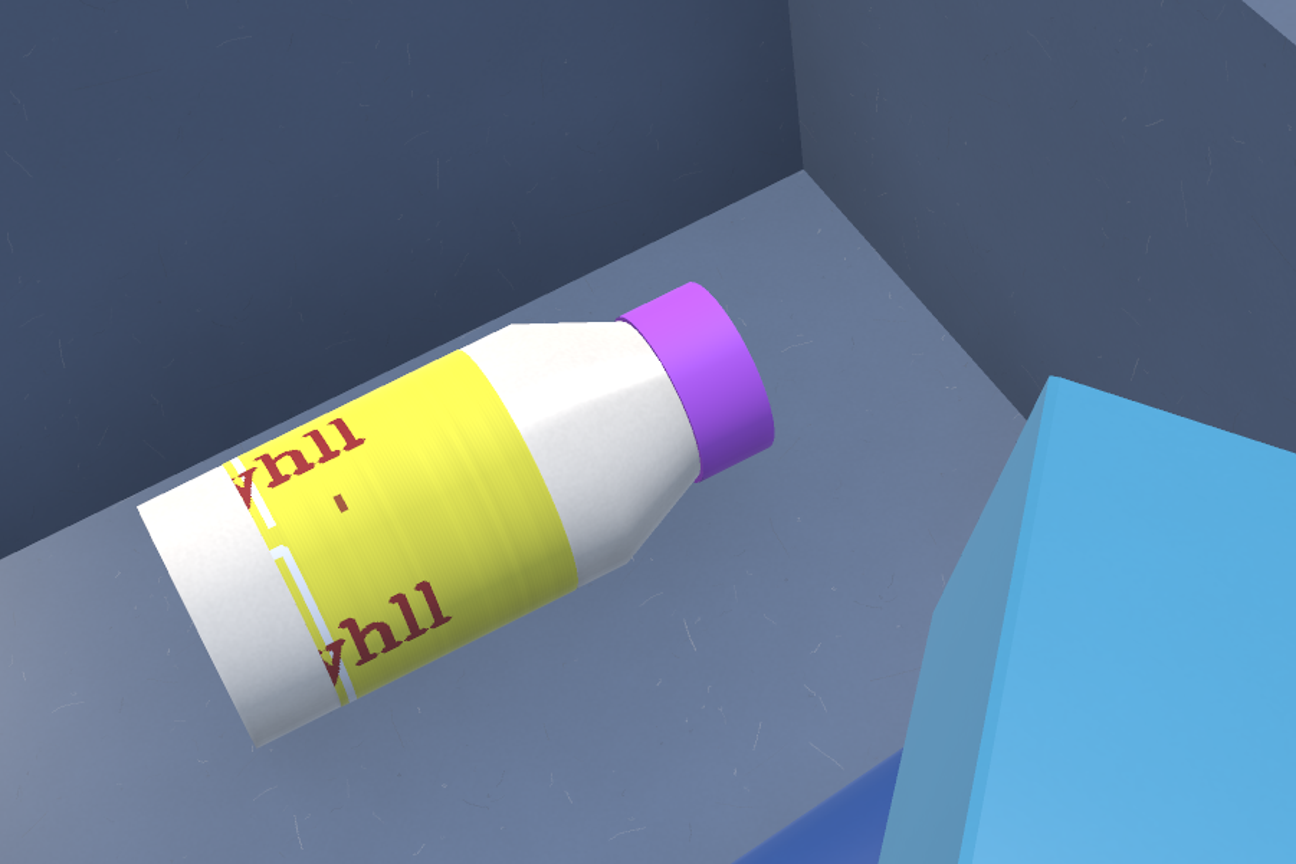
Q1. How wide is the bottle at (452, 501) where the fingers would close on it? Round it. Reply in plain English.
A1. The physical width of the bottle at (452, 501) comes out to 4 centimeters.

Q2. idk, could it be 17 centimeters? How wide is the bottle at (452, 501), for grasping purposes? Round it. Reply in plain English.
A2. The width across the bottle at (452, 501) works out to 4 centimeters.

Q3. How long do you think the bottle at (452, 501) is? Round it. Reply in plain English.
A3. The span of the bottle at (452, 501) along its longest direction is 10 centimeters.

